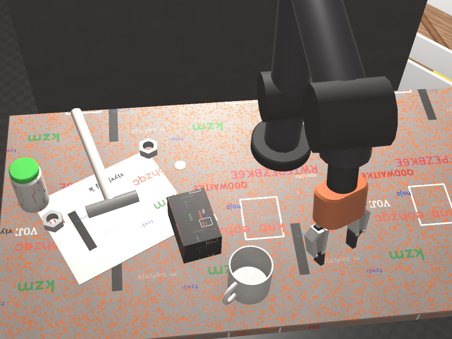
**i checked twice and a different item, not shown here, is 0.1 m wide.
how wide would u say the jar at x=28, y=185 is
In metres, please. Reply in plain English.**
Maybe 0.06 m.

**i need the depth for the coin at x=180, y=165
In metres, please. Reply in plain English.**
It's roughly 1.57 m from the lens.

